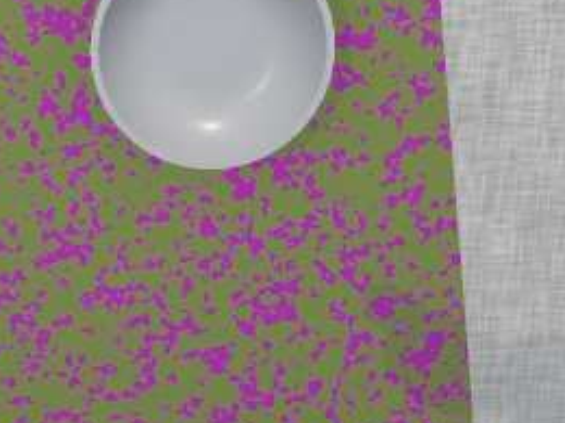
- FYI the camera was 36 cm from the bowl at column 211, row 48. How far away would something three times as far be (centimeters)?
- 108 cm
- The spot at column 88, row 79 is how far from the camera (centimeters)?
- 36.1 cm
